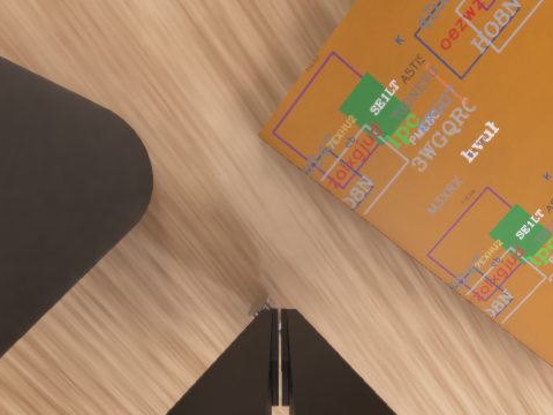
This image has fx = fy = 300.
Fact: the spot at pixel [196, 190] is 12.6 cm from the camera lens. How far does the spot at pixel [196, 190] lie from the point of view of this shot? 12.6 cm.
